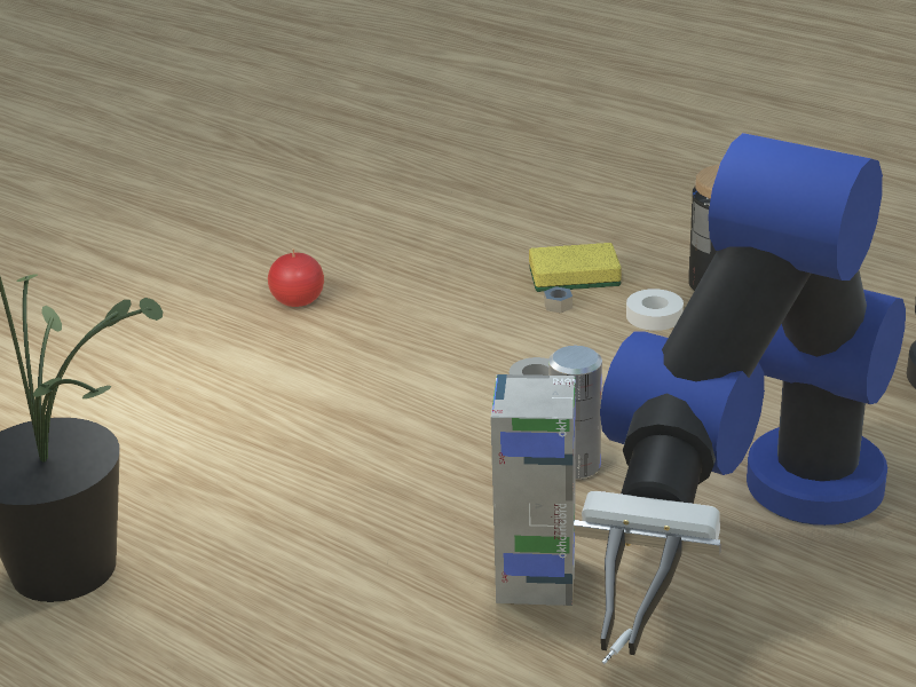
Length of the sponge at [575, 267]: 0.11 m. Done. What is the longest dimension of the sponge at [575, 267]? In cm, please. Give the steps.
Actual size ≈ 11.0 cm (from the question)
No estimate is needed, so the answer is 11.0 cm.
